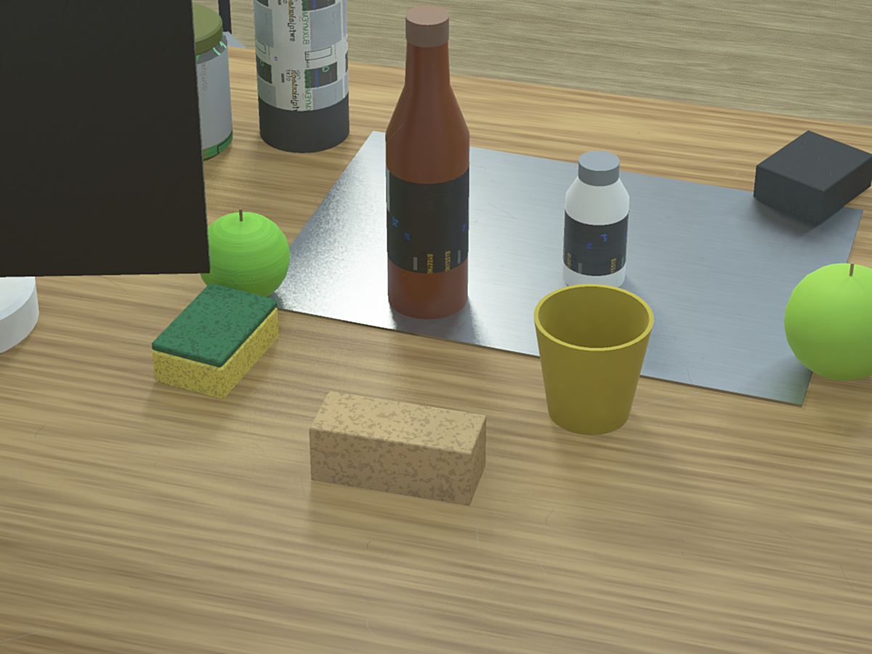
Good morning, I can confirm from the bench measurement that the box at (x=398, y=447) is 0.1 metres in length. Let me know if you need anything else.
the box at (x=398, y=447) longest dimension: 0.1 metres
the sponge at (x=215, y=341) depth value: 1.3 metres
